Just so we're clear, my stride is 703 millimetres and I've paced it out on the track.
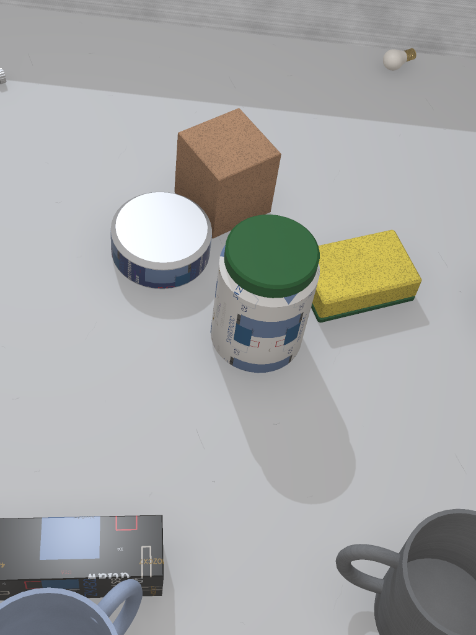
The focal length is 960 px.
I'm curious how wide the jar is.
72 millimetres
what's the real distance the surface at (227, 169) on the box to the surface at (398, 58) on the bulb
294 millimetres
